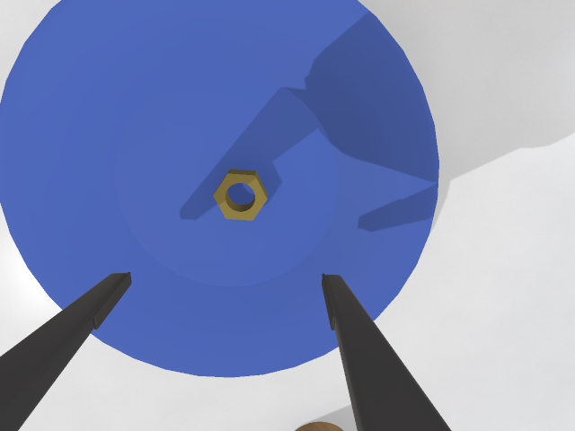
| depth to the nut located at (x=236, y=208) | 162 mm |
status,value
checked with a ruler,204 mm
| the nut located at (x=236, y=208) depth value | 204 mm |
